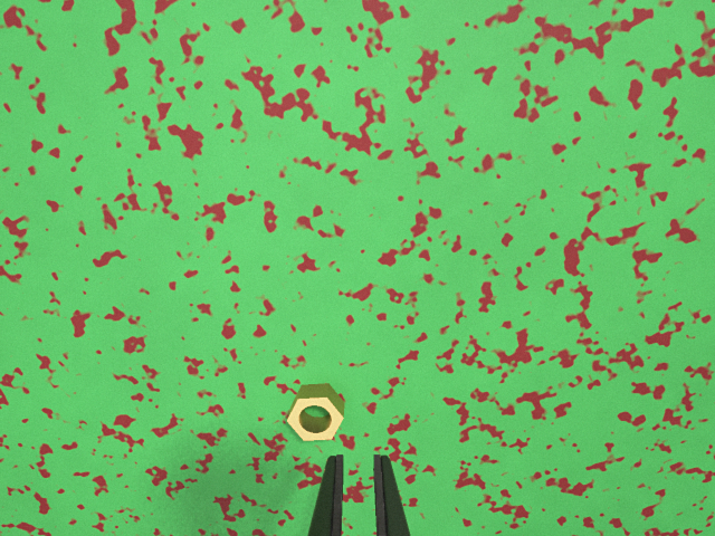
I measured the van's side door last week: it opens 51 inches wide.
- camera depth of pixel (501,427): 7.7 inches
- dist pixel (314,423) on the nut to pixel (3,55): 6.6 inches
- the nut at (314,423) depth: 7.6 inches
